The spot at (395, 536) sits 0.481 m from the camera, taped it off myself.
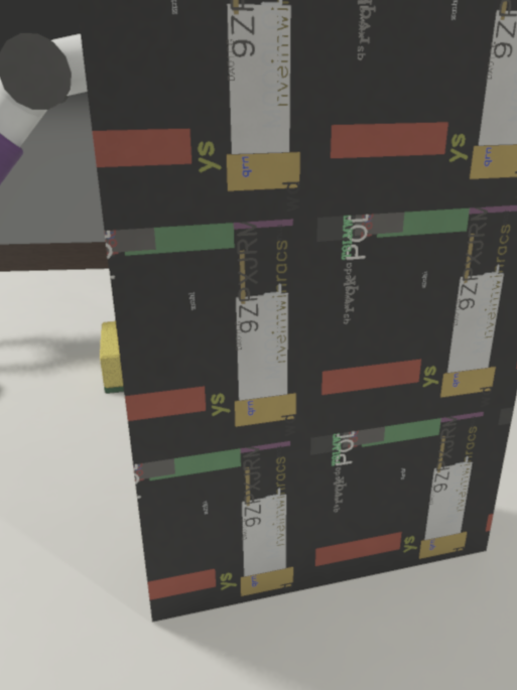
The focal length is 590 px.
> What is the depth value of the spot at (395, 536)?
0.481 m
